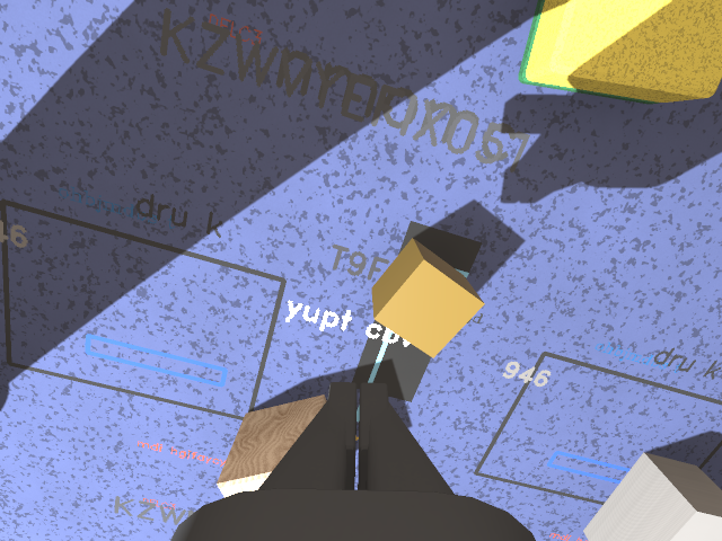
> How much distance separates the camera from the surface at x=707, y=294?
179 mm
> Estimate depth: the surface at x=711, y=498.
195 mm
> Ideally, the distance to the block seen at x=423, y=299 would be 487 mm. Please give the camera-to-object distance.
145 mm
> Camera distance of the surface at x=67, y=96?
147 mm
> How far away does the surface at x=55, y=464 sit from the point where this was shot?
218 mm
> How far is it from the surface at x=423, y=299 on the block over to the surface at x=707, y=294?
152 mm
